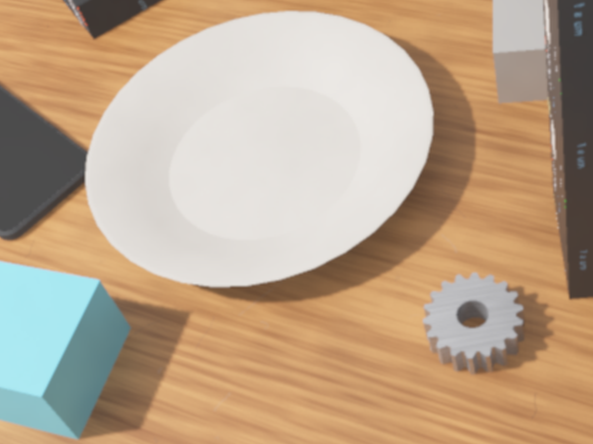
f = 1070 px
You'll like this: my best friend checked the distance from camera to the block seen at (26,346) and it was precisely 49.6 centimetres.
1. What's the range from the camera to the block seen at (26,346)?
49.6 centimetres
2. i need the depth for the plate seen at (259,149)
Around 59.2 centimetres
